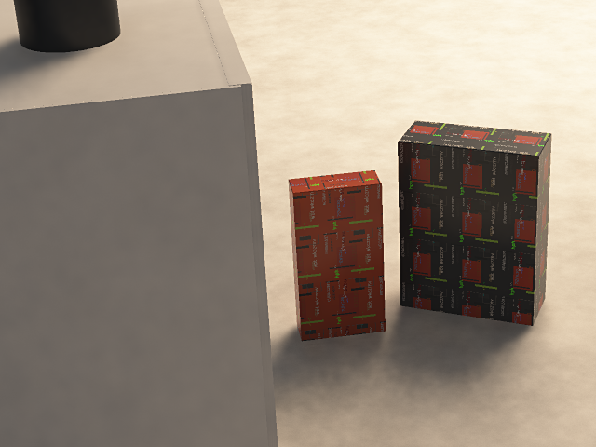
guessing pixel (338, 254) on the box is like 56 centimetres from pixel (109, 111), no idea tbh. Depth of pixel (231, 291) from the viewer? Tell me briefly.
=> About 96.1 centimetres.
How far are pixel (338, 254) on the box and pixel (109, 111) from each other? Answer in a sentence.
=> I get 54.3 centimetres.
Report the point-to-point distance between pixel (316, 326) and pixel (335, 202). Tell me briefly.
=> About 15.4 centimetres, straight-line.
